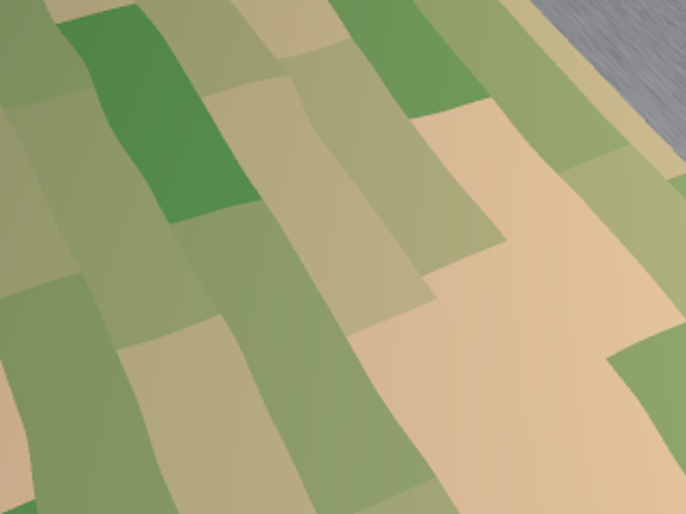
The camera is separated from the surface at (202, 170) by 29.8cm.
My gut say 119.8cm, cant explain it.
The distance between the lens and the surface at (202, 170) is 29.8cm.
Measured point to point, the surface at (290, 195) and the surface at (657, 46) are 150.6cm apart.
